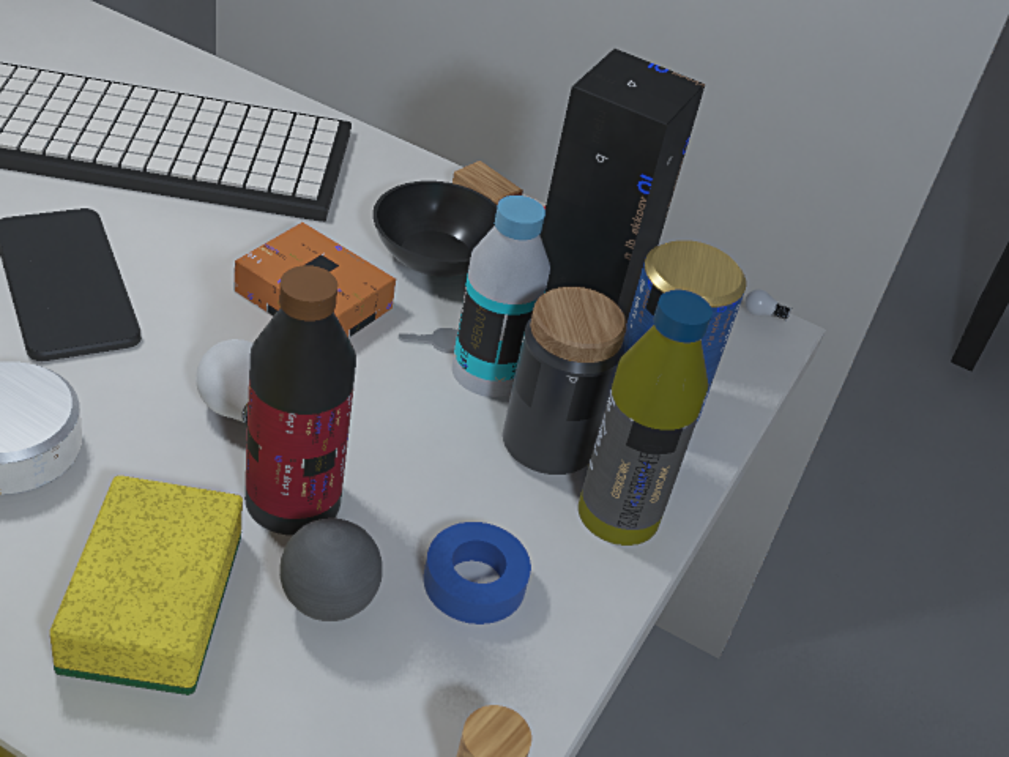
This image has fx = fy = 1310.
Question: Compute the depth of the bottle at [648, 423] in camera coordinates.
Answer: 74.4 centimetres

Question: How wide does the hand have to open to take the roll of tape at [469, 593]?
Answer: 5.9 centimetres

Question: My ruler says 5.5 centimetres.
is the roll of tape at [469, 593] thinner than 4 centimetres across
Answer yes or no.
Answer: no

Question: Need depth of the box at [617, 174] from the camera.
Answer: 79.7 centimetres

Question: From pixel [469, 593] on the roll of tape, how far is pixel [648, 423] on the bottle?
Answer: 13.1 centimetres

